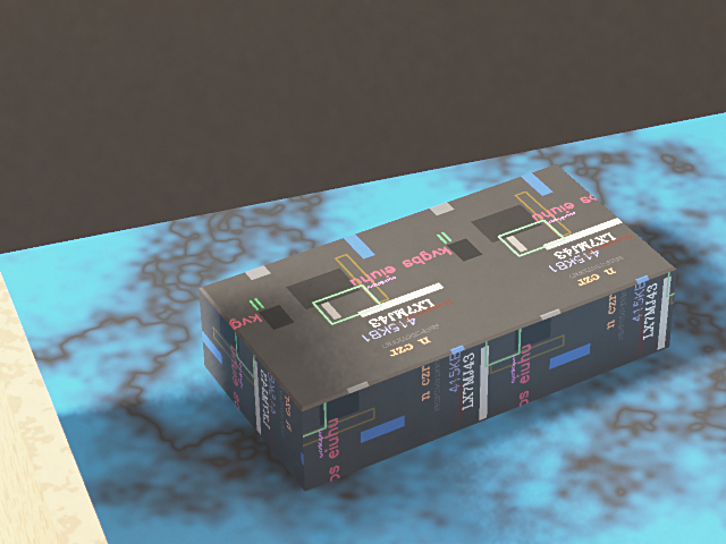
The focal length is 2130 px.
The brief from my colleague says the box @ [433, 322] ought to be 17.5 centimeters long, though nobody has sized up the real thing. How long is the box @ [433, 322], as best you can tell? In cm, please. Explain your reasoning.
Distance from the camera ≈ 66.8 cm
Edges: (231, 398), (638, 237)
Span in the image = √((638 − 231)² + (398 − 237)²) = 438 px
Real span = distance from the camera × span in the image / focal length = 66.8 × 438 / 2130 = 13.7 cm
